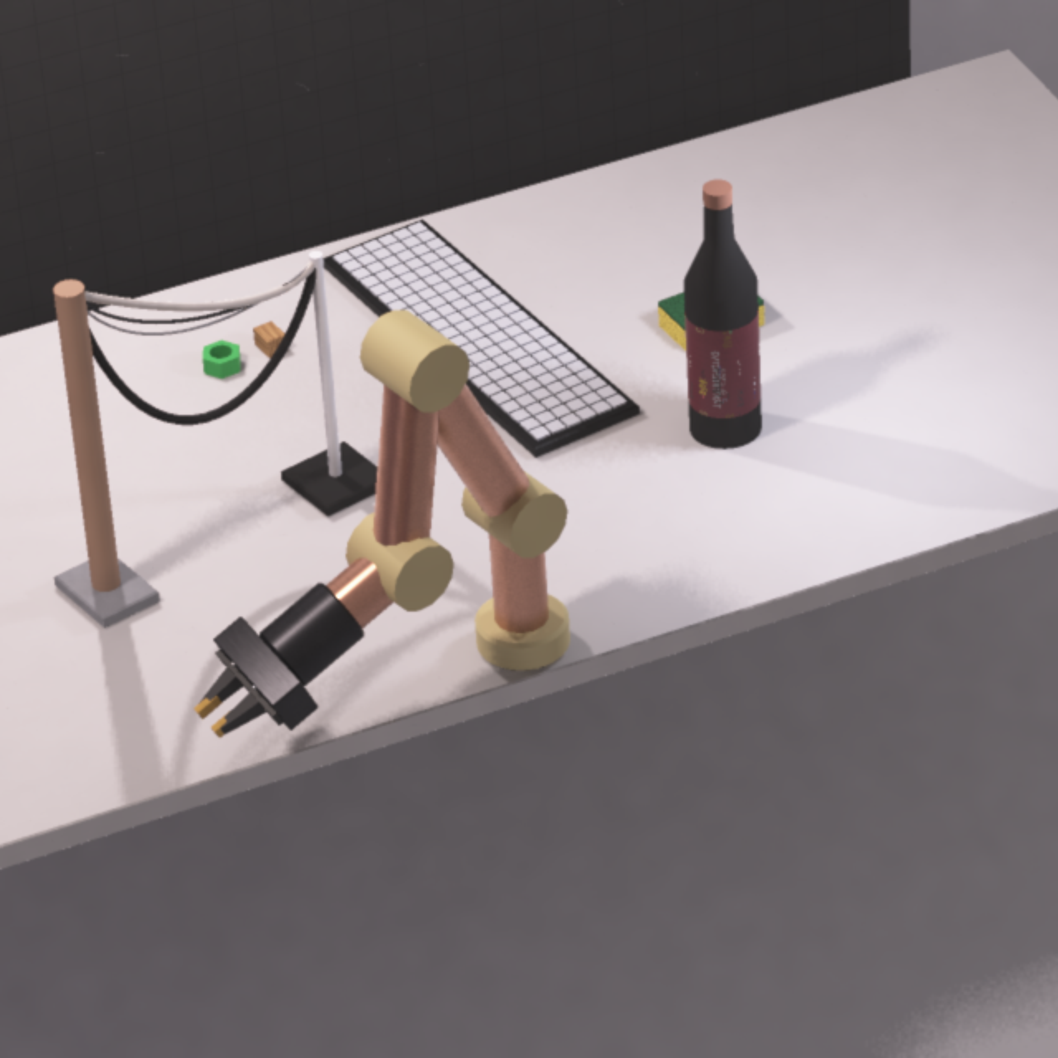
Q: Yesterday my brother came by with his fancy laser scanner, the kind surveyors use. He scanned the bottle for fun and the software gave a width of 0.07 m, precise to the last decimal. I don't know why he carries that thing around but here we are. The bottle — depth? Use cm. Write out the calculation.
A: True span = 7.0 cm, as given
Edge pixels: (684, 315), (757, 312)
Span in pixels = sqrt((757 - 684)^2 + (315 - 312)^2) = 73 px
Focal length: about 5250 px
Depth = focal length * true span / span in pixels = 5250 * 7.0 / 73 = 503.4 cm
